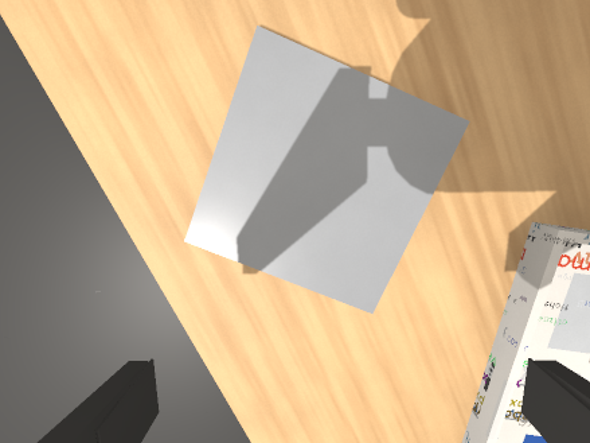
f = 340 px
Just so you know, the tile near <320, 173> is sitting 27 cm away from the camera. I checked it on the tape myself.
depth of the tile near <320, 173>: 27 cm.
